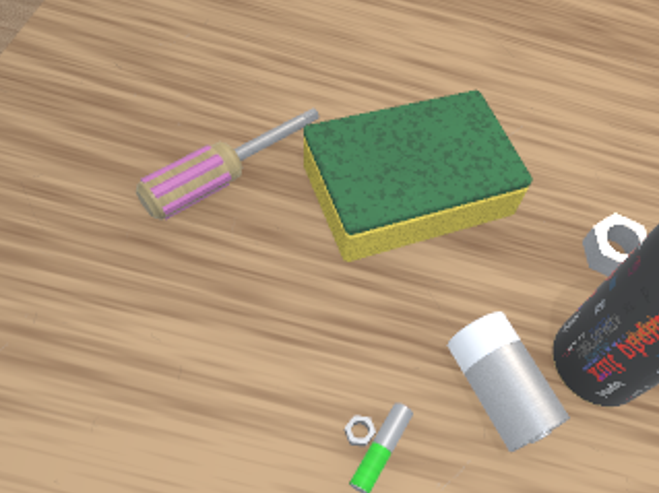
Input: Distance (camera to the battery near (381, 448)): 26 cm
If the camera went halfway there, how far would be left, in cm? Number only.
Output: 13
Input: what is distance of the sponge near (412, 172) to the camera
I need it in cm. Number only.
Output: 31
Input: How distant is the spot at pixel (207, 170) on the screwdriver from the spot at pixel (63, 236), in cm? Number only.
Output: 8
